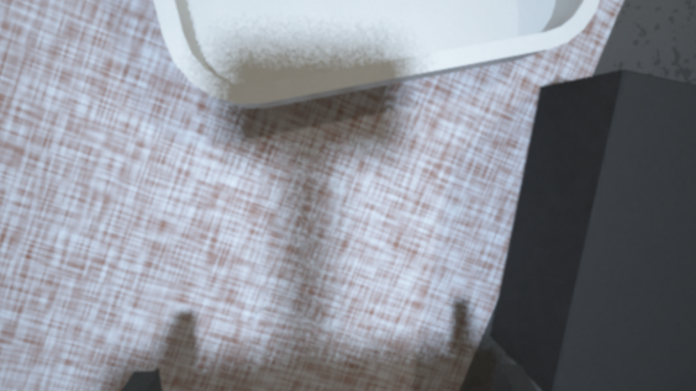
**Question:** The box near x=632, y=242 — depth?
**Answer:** 135 mm

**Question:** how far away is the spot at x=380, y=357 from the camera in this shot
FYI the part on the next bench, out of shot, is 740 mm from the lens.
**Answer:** 181 mm

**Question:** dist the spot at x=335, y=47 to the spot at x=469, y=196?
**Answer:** 89 mm

